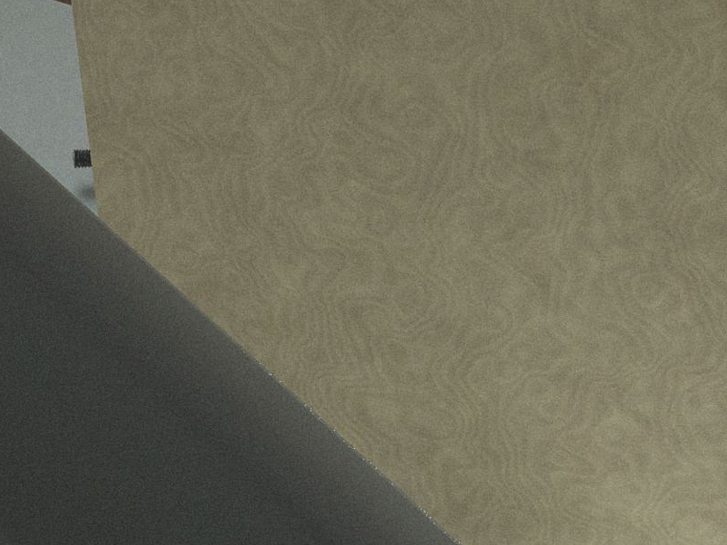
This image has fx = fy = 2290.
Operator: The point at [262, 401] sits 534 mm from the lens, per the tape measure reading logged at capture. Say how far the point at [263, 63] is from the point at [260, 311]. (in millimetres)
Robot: 127 mm
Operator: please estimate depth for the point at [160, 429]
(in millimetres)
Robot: 519 mm
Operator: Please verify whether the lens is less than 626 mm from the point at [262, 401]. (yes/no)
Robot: Yes
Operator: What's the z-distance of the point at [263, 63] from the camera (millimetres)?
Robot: 861 mm
